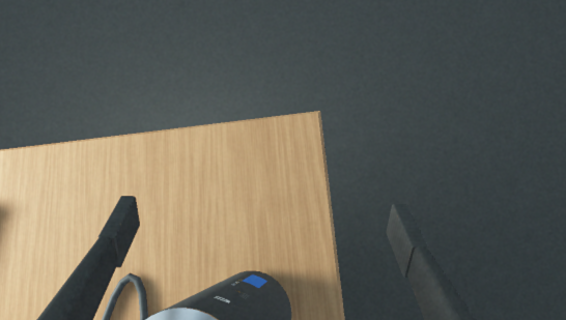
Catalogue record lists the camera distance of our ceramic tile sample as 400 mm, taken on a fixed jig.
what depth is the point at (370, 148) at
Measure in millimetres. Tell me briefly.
Roughly 1192 mm from the viewpoint.
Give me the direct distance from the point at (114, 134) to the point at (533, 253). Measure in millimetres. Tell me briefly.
The distance is about 1315 mm.
